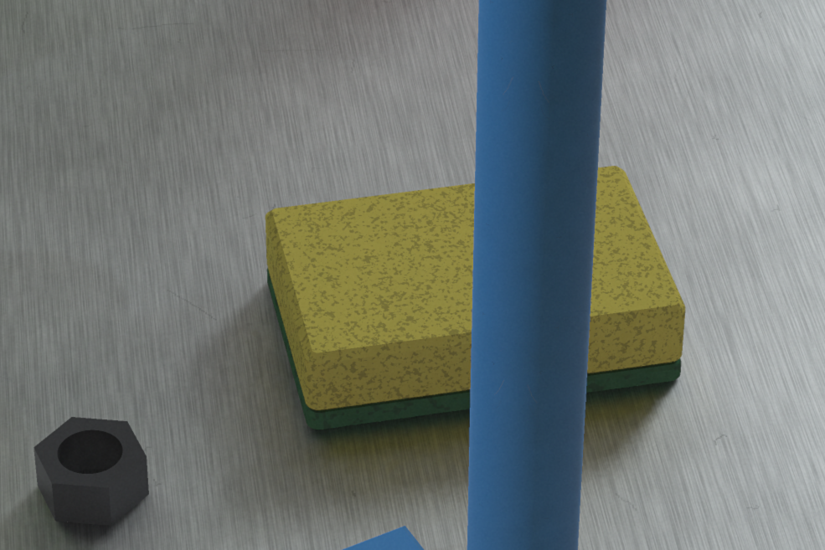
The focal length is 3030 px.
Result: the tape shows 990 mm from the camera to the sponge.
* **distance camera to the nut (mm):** 969
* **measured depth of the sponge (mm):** 990
